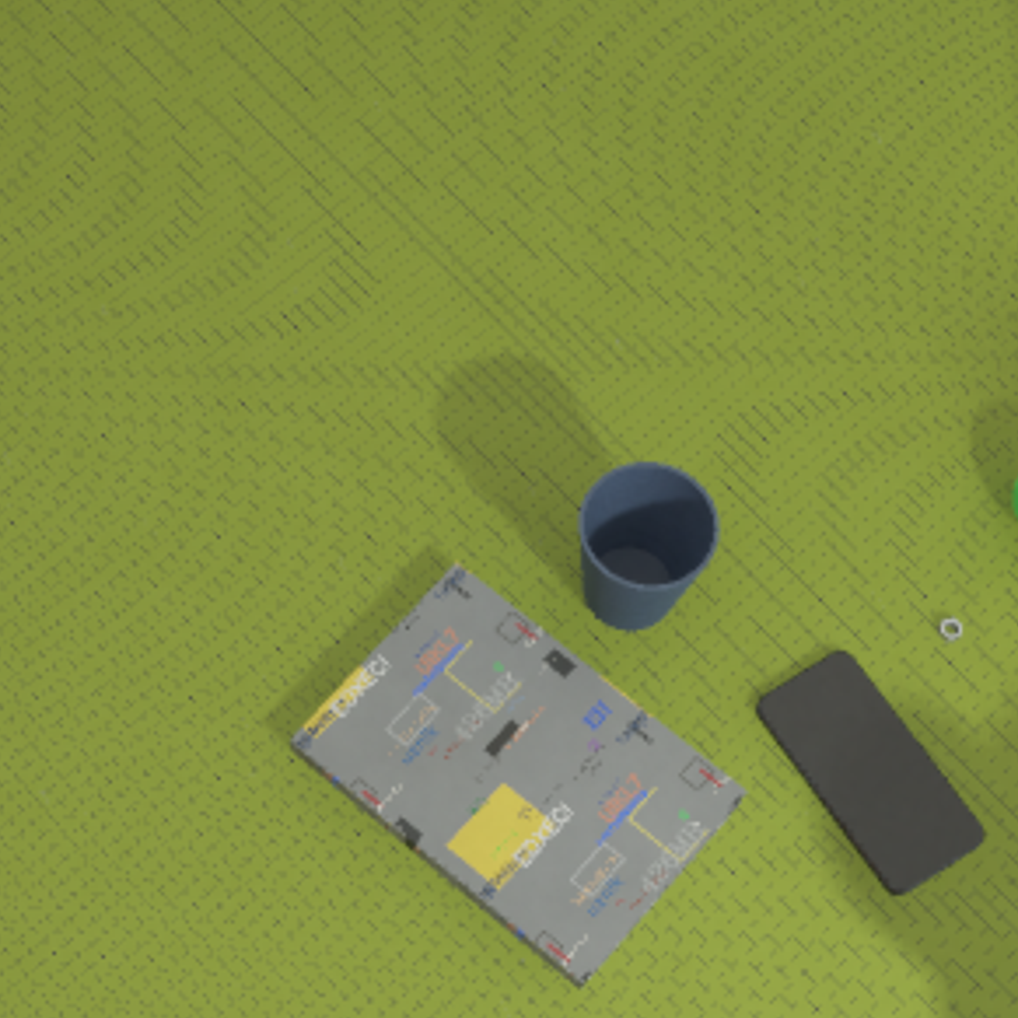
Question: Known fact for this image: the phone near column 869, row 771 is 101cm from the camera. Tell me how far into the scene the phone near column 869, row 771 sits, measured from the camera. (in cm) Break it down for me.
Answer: Depth ≈ 101.0 cm (your figure)
No estimate is needed, so the answer is 101.0 cm.
